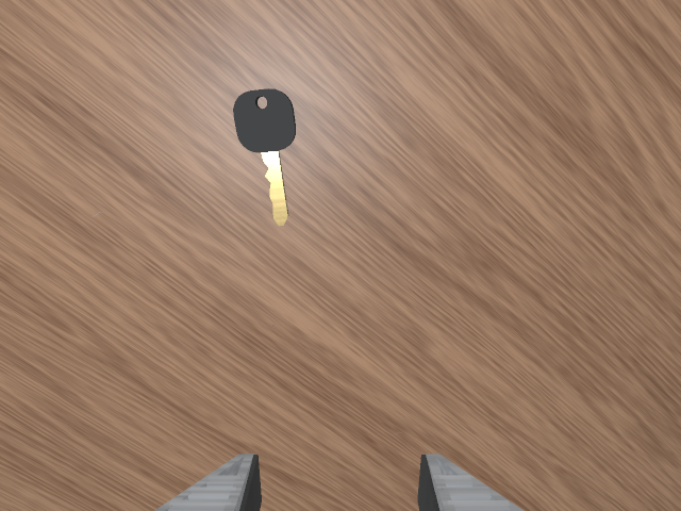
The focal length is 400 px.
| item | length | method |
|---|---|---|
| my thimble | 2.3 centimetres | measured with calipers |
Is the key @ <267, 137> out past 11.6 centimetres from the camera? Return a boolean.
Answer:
True
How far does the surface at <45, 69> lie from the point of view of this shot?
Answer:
Close to 13.4 centimetres.
